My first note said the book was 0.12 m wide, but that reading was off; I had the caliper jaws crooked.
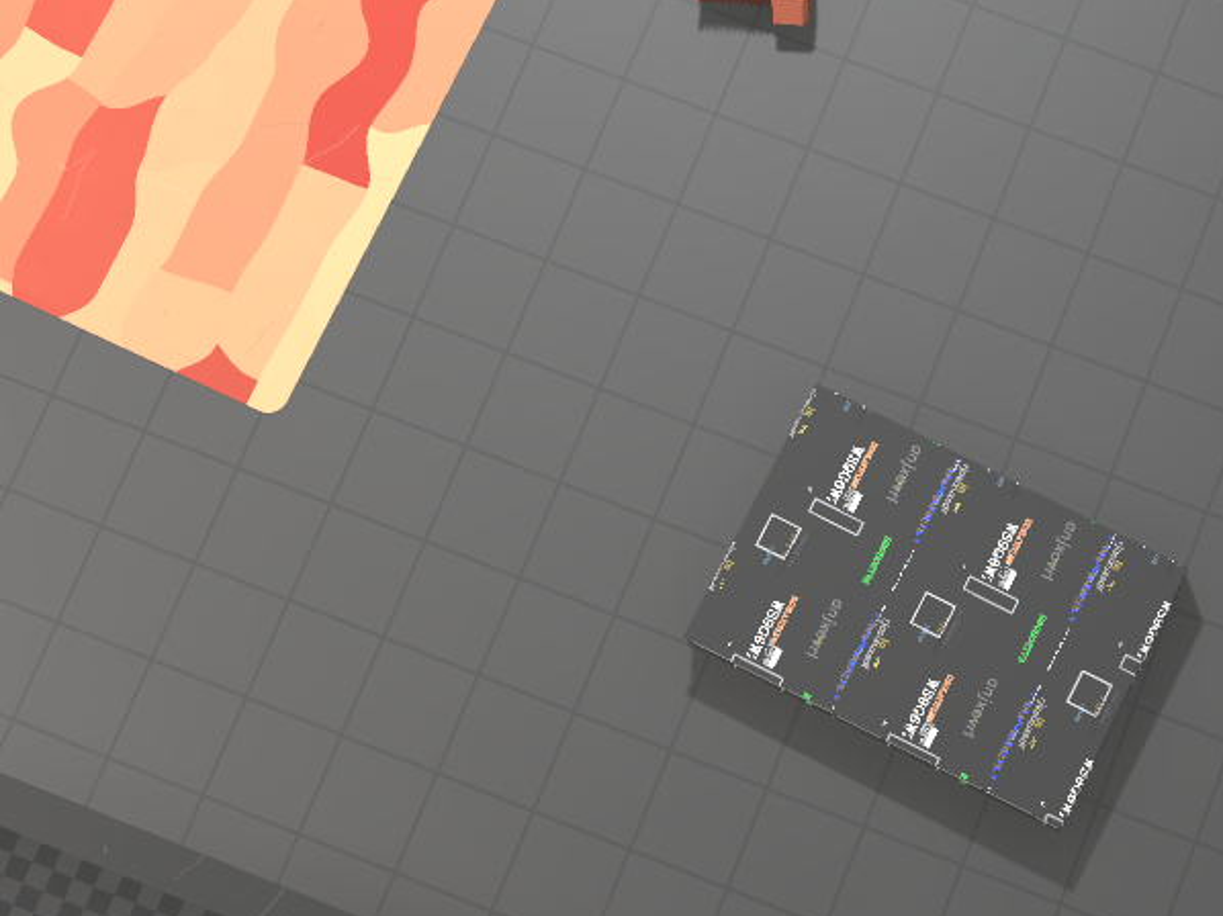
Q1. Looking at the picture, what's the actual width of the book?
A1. Around 0.14 m, I'd say.

